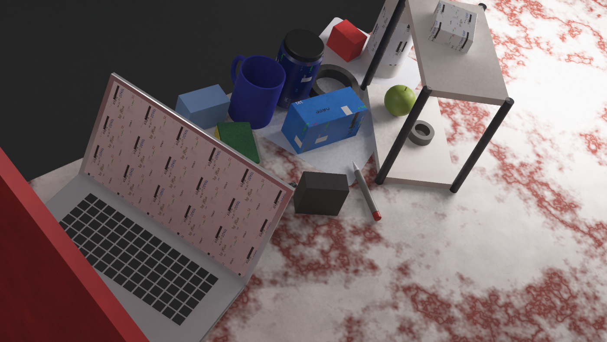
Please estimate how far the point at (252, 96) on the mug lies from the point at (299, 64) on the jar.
approximately 0.1 m

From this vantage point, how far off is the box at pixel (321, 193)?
approximately 1.6 m

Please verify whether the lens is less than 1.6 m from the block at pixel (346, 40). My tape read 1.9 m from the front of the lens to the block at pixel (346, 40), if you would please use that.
no

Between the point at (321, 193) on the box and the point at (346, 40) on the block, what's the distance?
approximately 0.4 m

